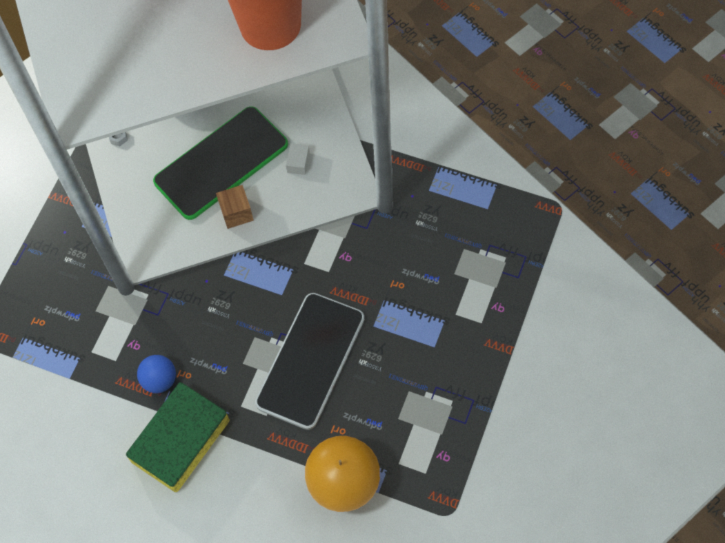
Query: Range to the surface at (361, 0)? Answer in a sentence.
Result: The range from the camera to the surface at (361, 0) is 229.3cm.
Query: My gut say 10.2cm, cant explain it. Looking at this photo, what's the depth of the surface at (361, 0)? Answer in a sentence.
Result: The surface at (361, 0) is at a depth of 229.3cm.
